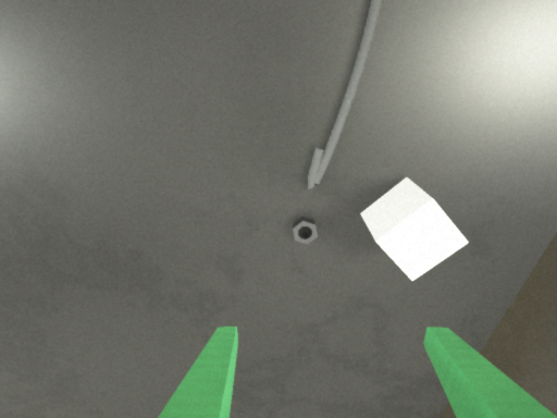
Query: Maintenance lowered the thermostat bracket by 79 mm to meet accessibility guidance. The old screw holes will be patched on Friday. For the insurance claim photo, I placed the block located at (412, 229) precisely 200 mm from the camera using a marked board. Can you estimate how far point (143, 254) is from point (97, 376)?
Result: About 145 mm.
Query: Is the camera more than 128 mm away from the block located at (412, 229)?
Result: Yes.
